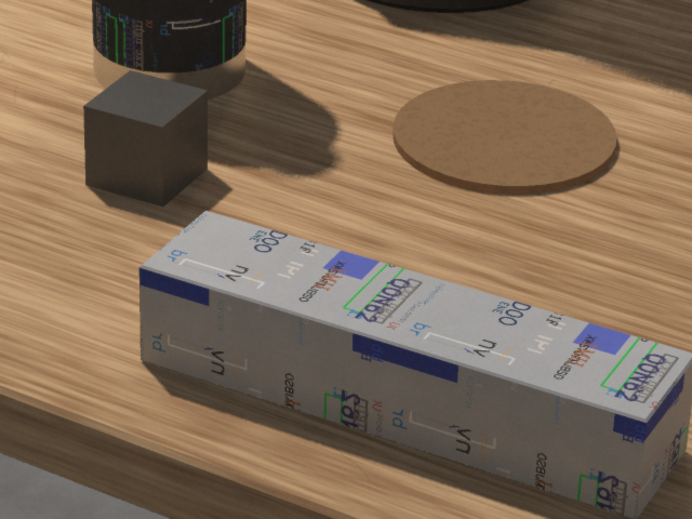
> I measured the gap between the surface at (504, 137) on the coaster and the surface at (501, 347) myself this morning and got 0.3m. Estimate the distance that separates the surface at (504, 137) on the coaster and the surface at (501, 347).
0.3m
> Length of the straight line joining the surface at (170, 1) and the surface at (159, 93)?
0.082m
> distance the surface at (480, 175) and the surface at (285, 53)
0.191m
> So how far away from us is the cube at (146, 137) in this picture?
1.365m
